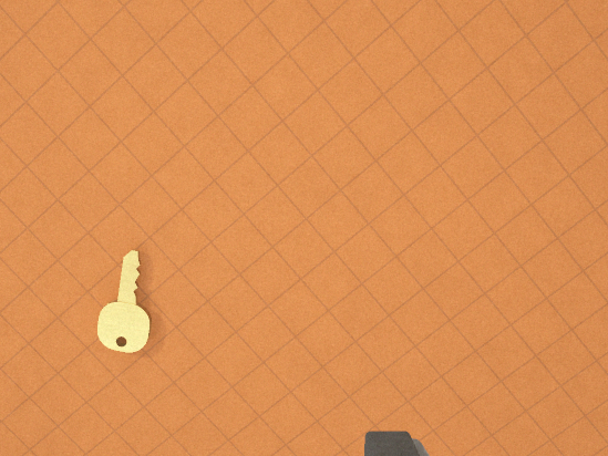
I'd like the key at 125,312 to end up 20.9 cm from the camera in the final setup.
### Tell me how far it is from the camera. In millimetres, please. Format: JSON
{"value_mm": 202}

